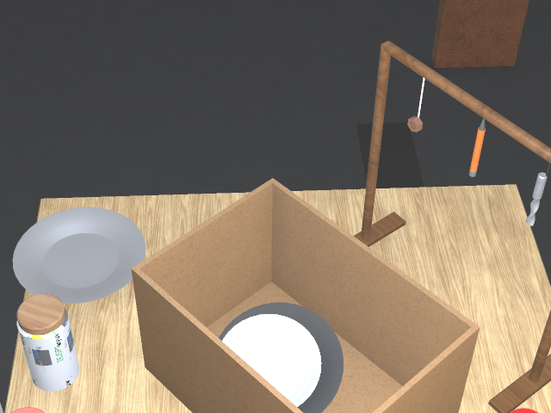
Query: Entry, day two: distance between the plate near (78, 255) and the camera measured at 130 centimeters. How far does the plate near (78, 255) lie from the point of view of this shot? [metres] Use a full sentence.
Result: The camera sees the plate near (78, 255) at a depth of 1.3 m.
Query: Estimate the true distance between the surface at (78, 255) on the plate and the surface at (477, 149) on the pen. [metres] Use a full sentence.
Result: From the surface at (78, 255) on the plate to the surface at (477, 149) on the pen it is 0.56 m.
